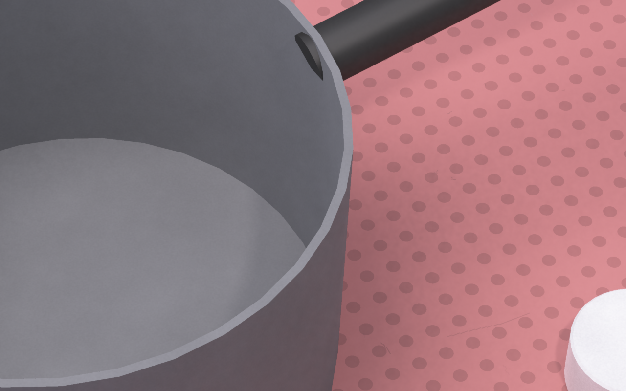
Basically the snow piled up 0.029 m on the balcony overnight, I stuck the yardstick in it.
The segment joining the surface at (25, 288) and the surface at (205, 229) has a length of 0.071 m.
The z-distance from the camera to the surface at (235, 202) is 0.843 m.
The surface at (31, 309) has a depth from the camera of 0.81 m.
